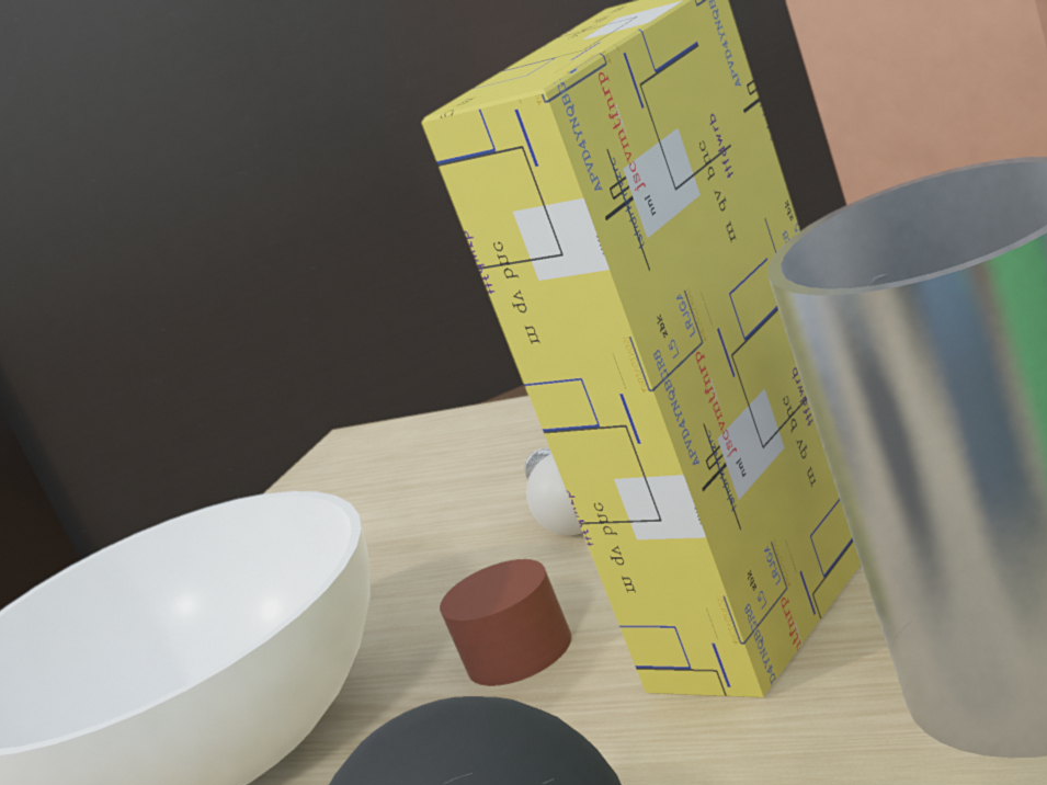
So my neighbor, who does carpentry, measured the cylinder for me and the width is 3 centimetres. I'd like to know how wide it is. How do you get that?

Physical size = 3.0 cm (your figure)
There's nothing to calculate: the width is 3.0 cm.
